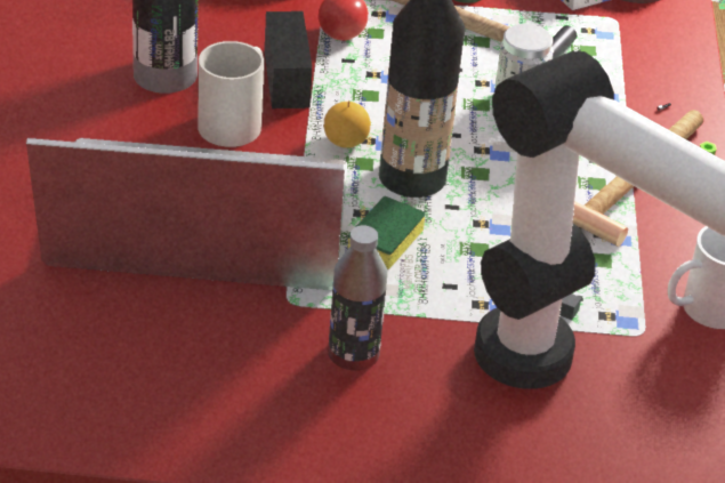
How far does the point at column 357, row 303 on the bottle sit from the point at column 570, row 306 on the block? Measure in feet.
0.9
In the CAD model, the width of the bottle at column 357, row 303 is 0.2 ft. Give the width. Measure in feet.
0.2
